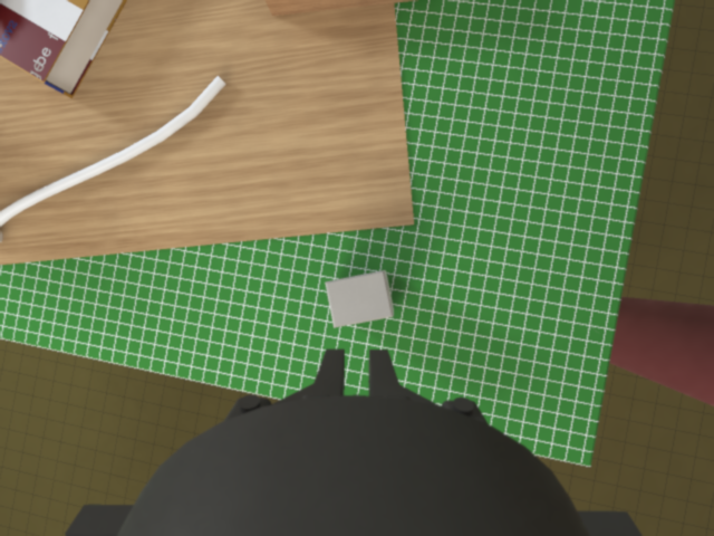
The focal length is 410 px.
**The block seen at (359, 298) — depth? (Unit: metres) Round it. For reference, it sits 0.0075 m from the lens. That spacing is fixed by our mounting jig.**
Roughly 0.22 m. The 0.0075 m figure must have the wrong number or unit.

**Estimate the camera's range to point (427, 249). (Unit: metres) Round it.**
0.25 m.

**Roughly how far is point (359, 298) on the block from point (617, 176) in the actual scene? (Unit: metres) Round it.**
0.17 m.

